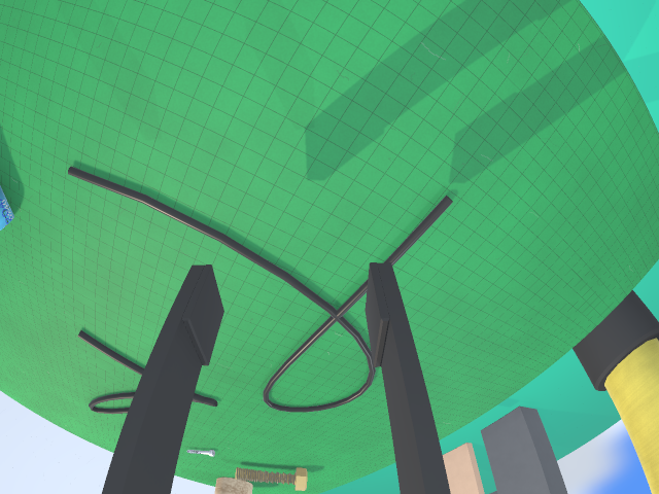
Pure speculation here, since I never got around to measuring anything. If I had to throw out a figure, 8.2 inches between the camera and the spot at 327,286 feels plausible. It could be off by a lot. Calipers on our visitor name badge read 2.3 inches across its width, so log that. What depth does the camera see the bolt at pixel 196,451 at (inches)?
about 10.9 inches

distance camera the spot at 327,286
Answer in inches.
about 5.9 inches

